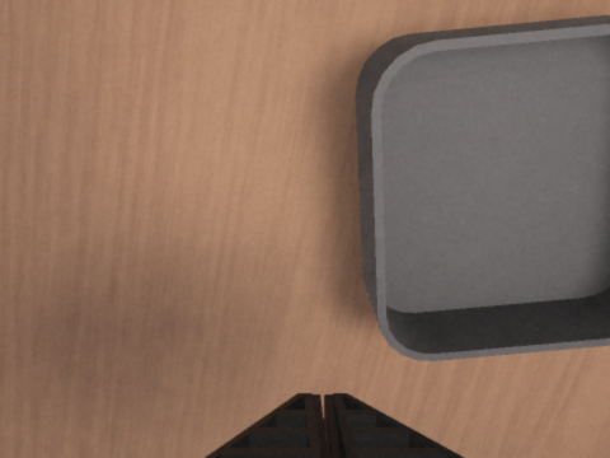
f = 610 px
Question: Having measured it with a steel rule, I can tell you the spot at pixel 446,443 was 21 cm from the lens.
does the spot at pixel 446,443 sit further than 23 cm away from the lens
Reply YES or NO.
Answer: NO

